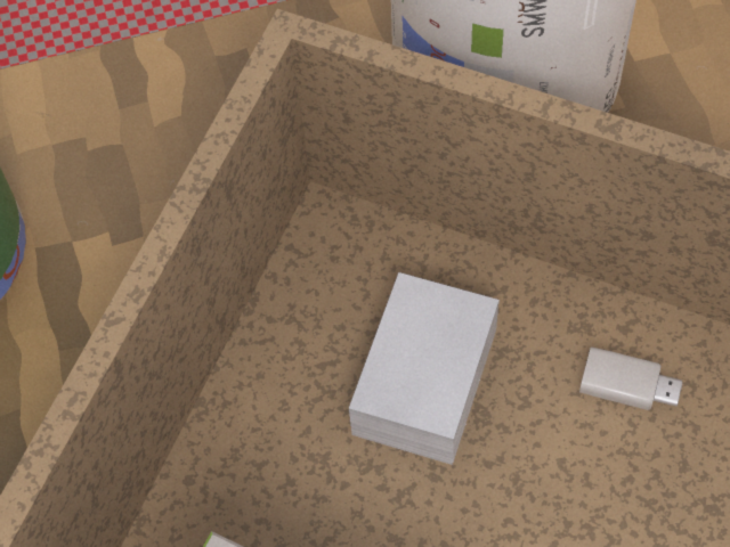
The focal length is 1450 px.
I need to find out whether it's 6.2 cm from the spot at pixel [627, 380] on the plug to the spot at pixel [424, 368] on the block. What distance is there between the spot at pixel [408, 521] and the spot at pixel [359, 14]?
18.2 cm
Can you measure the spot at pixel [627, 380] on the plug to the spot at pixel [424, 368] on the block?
5.9 cm
